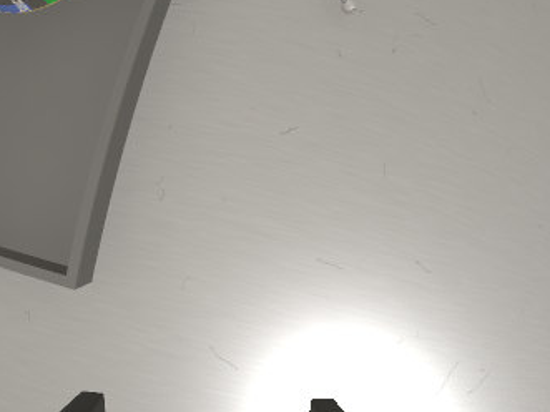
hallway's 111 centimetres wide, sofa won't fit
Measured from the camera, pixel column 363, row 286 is 18 centimetres away.
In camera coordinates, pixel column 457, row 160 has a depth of 19 centimetres.
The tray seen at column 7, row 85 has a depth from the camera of 16 centimetres.
